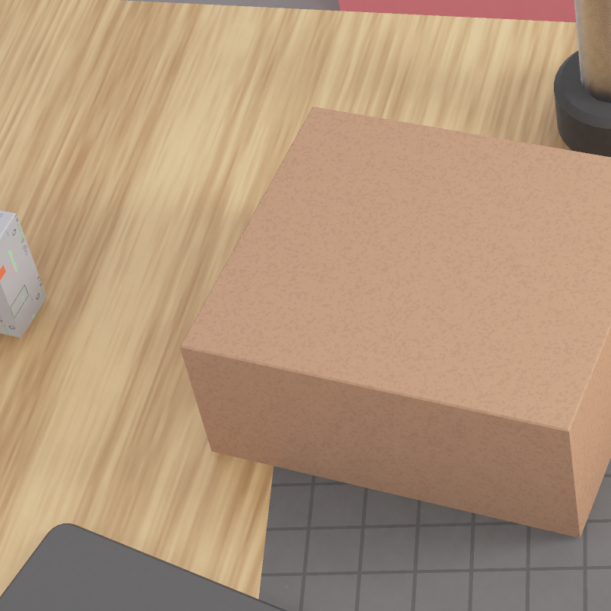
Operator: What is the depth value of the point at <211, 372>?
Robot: 103.7 cm
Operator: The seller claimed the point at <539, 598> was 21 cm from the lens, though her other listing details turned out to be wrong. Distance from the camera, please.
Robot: 100.3 cm
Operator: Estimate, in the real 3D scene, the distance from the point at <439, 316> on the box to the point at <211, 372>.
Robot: 11.3 cm
